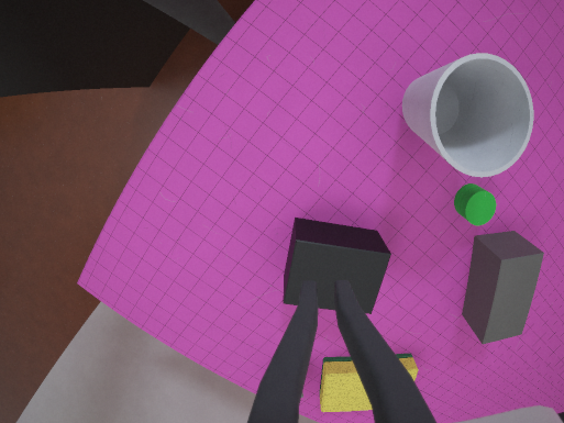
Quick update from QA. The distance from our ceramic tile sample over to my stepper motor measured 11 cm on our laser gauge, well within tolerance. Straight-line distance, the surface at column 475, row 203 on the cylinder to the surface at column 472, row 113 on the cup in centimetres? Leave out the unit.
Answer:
7
